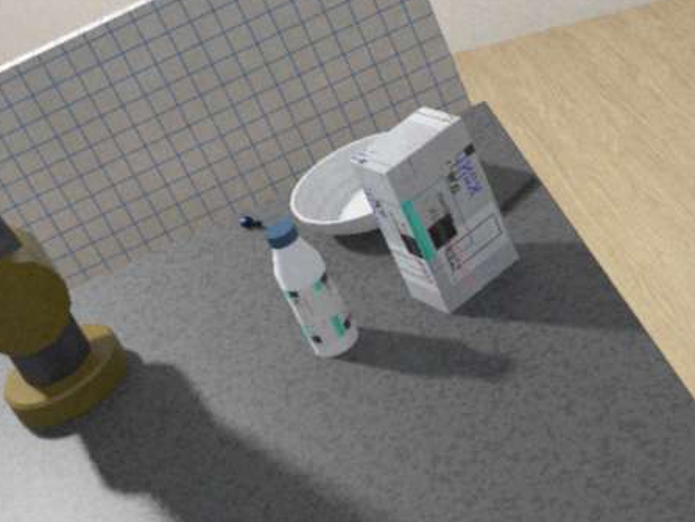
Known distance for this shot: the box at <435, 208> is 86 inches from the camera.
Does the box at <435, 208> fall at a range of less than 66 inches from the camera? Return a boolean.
False
